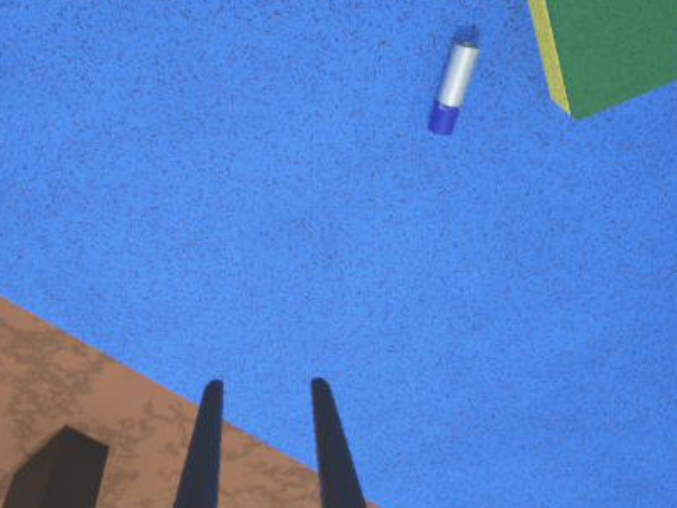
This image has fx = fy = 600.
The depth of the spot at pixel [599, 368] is 493 millimetres.
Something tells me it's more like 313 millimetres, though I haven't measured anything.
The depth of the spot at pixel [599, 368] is 493 millimetres.
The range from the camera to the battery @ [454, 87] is 327 millimetres.
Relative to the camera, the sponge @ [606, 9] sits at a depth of 296 millimetres.
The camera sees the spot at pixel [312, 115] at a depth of 340 millimetres.
